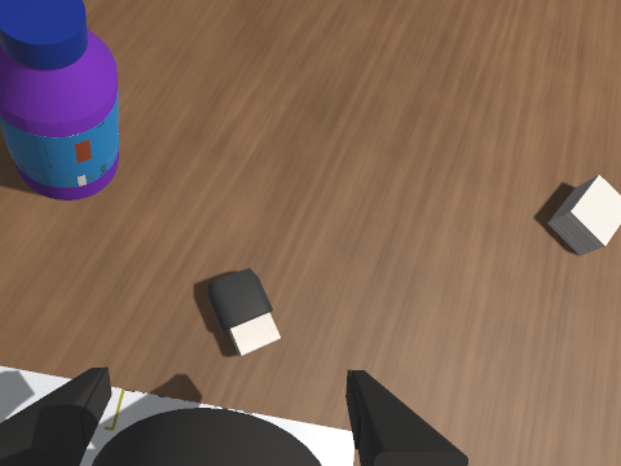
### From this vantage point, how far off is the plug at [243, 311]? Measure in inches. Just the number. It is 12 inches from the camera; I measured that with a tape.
12

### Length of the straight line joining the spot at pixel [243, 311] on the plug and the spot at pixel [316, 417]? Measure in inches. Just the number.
3.2

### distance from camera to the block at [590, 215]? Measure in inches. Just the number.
16.6

